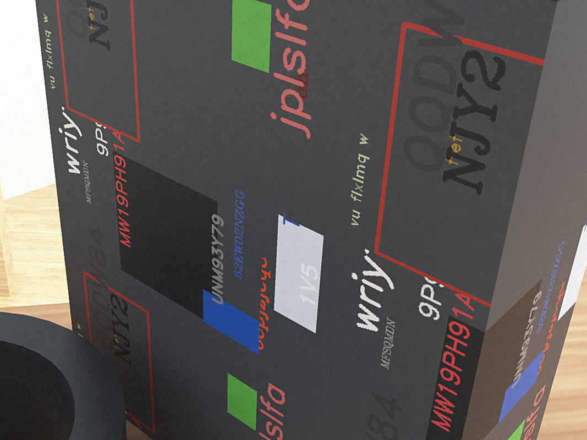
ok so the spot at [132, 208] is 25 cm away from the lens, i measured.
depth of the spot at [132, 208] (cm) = 25
